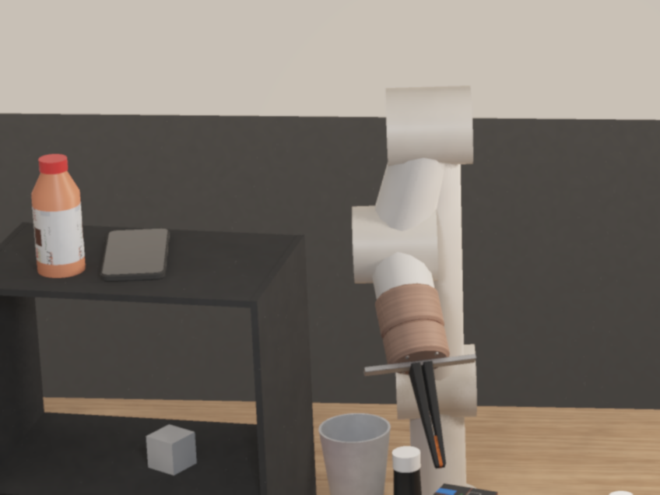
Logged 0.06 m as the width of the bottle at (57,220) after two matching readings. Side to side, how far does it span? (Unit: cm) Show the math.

Real span ~ 6.0 cm (as stated)
Answer: 6.0 cm
